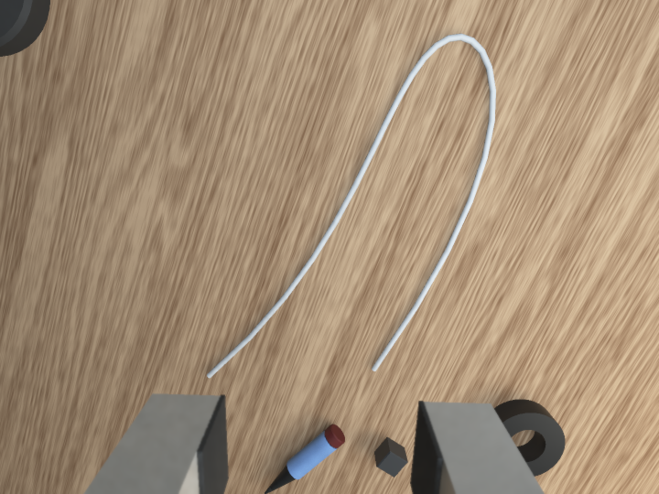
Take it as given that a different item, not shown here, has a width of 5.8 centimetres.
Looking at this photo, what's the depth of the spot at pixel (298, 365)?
35.2 centimetres.
